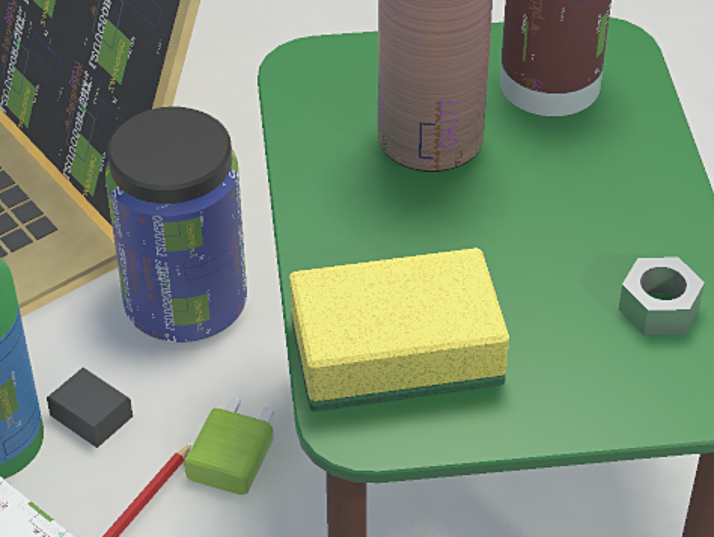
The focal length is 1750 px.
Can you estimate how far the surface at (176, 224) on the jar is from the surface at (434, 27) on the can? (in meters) around 0.293 m
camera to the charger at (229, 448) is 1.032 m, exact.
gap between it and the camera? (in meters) 1.032 m
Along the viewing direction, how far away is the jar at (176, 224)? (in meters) around 1.034 m
